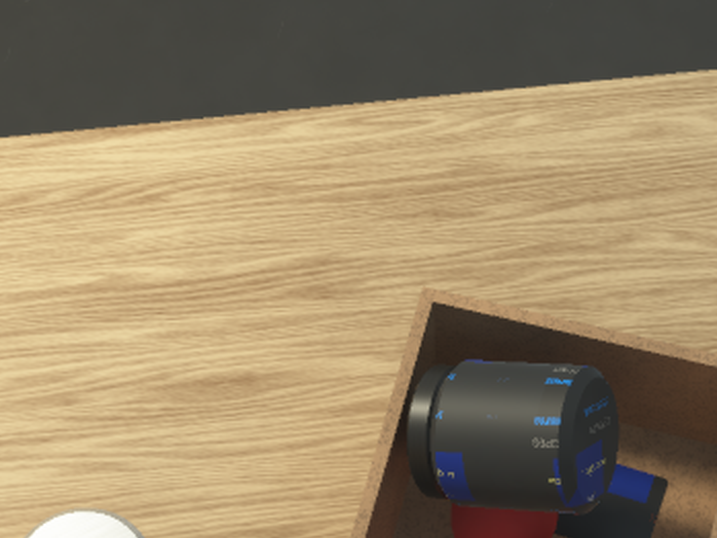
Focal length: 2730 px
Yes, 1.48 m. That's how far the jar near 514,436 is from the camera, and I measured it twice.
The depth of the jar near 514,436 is 1.48 m.
